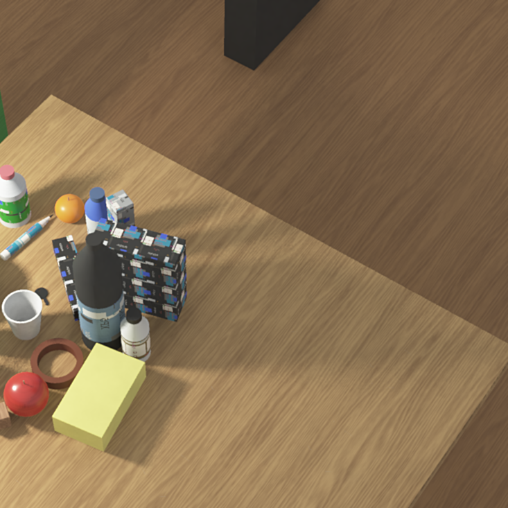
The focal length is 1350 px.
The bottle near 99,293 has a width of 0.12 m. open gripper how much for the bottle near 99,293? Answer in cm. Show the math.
True span ≈ 12.0 cm (given)
So the width is 12.0 cm.
